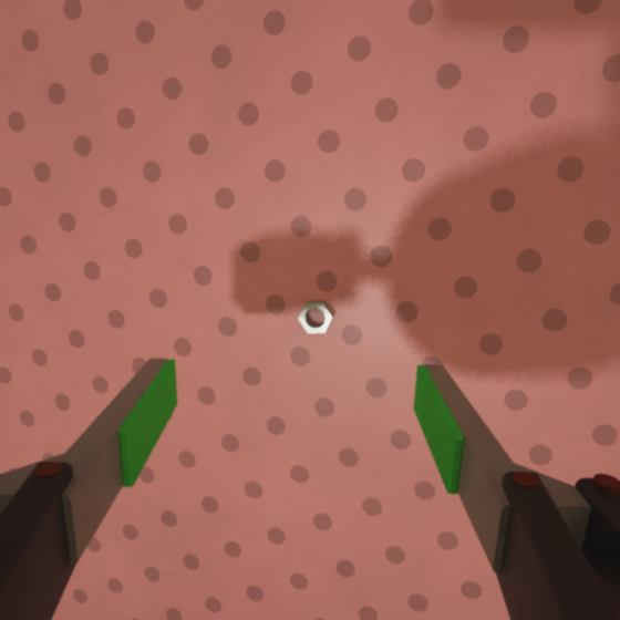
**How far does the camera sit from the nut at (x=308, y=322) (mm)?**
223

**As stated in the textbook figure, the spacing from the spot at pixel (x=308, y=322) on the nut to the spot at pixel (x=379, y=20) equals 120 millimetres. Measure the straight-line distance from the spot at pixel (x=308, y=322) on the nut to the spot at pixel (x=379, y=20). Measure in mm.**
120

